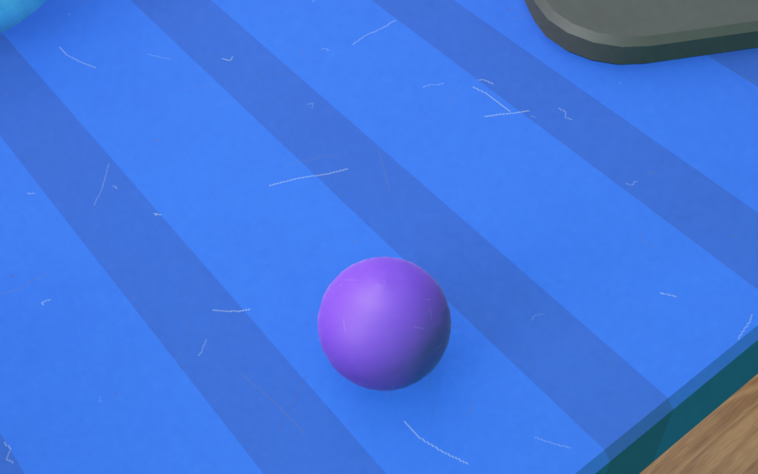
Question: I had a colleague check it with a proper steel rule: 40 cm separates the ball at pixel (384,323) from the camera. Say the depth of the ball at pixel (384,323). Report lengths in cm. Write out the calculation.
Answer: Distance from the camera = 40.0 cm (from the question)
So the depth is 40.0 cm.
